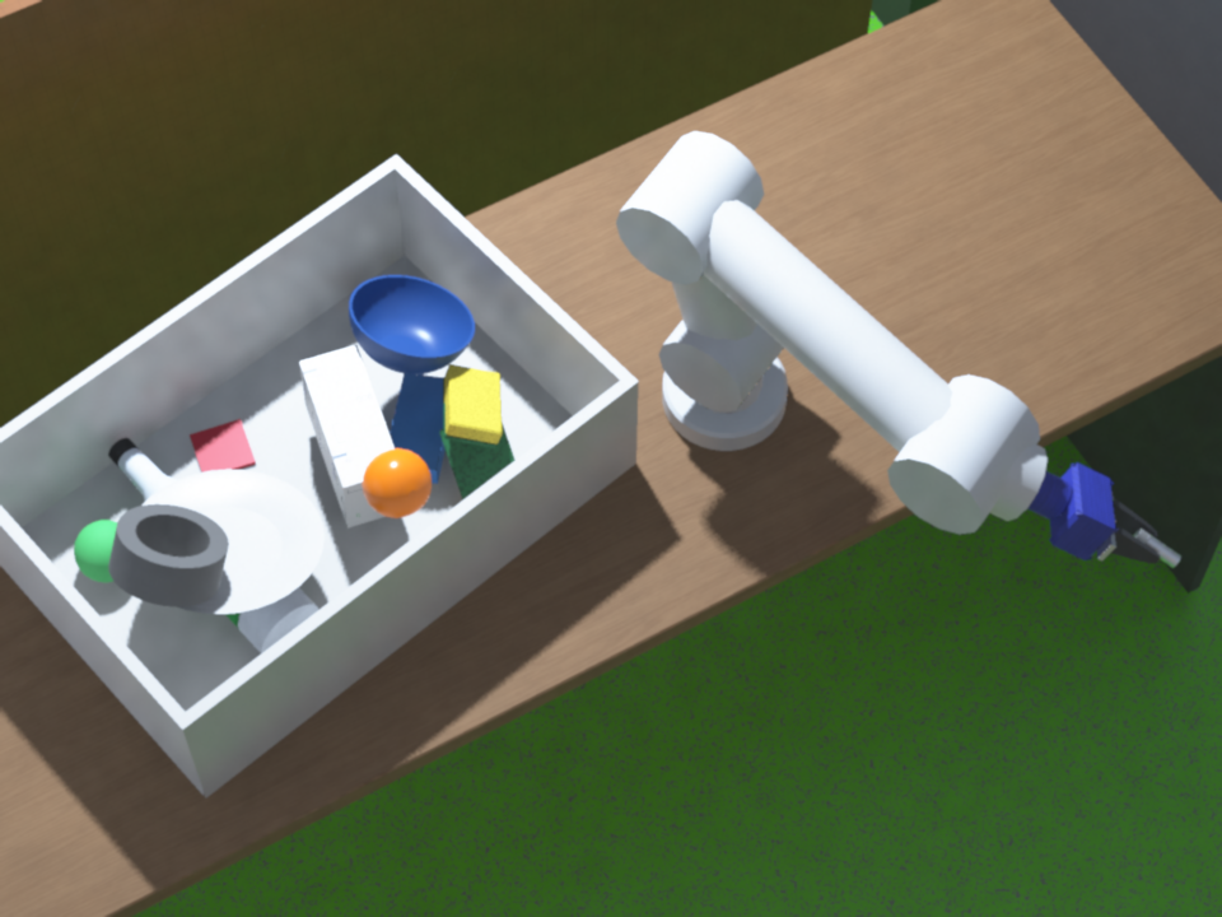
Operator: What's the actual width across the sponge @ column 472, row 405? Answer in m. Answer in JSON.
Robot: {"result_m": 0.06}
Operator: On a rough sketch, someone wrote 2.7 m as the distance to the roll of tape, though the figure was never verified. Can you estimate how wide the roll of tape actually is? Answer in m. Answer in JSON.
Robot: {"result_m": 0.11}
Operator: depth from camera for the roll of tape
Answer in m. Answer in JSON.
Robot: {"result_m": 2.54}
